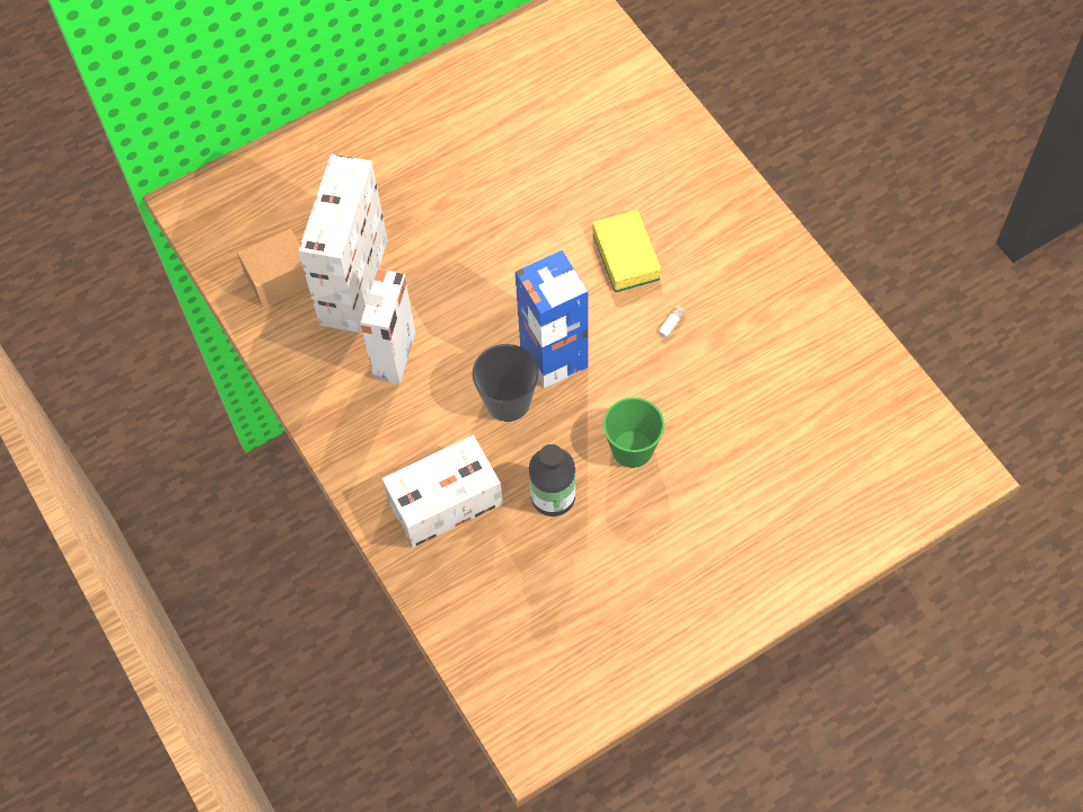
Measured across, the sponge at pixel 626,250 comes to 0.07 metres.
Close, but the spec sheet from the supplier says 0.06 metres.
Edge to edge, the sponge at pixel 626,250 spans 0.06 metres.
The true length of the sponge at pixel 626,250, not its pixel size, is 0.09 metres.
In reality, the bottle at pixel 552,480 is 0.05 metres wide.
